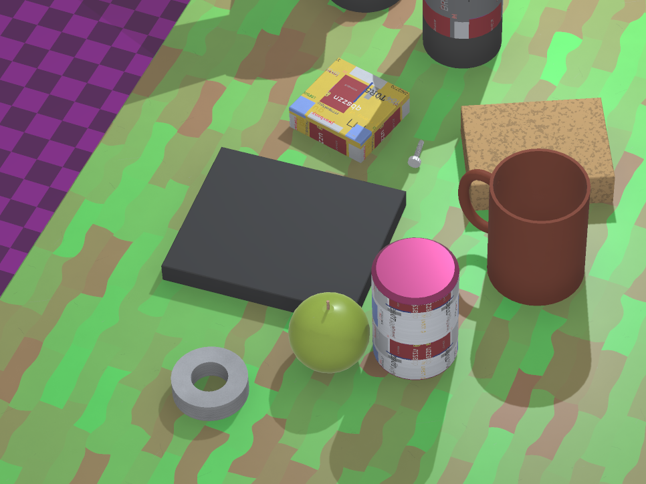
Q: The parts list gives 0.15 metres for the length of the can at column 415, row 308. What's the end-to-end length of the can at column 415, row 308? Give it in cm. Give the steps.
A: Physical span = 15.0 cm (given)
There's nothing to calculate: the length is 15.0 cm.
